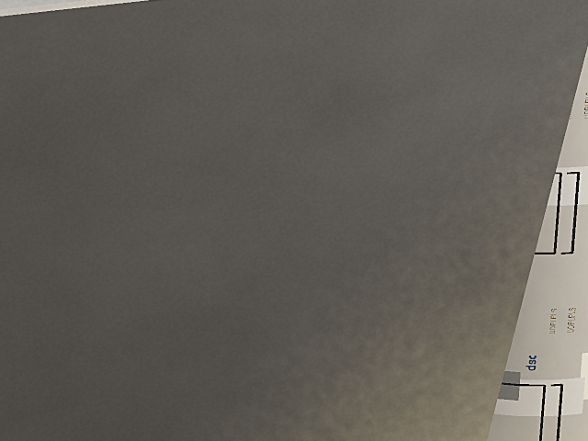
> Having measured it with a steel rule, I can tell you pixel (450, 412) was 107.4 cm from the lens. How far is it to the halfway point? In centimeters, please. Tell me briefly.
It works out to 53.7 centimetres.
